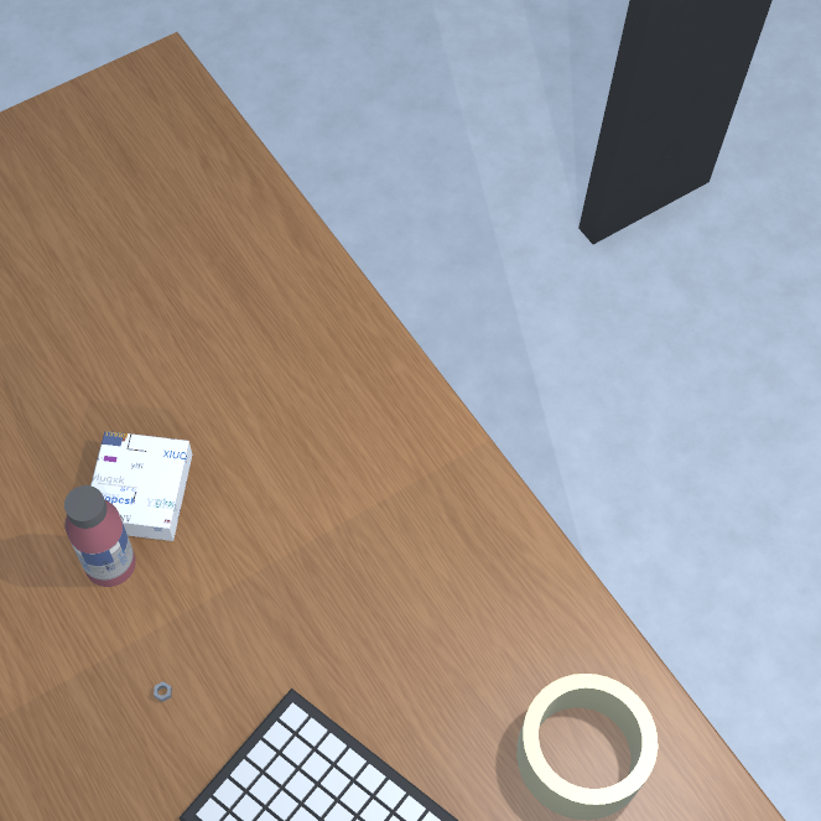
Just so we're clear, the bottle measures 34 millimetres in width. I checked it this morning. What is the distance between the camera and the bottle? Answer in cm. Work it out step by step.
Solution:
True size = 3.4 cm (as stated)
Endpoints: (73, 545), (123, 525)
Size in the image = sqrt((123 - 73)^2 + (545 - 525)^2) = 54 px
Focal length ≈ 1340 px
Distance from the camera = focal length * true size / size in the image = 1340 * 3.4 / 54 = 84.4 cm
